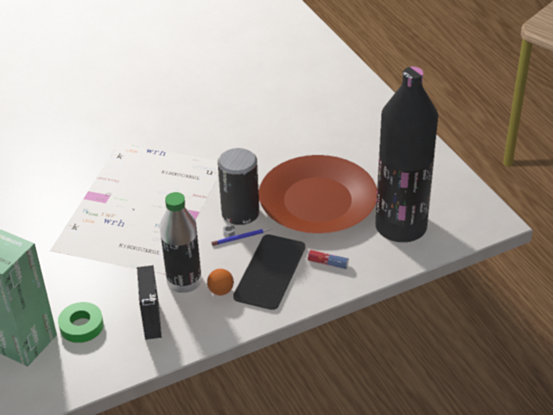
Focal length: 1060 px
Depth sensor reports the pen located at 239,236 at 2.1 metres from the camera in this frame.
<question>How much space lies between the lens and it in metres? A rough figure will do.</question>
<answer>2.1</answer>
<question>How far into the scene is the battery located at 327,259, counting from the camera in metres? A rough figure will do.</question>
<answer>2</answer>
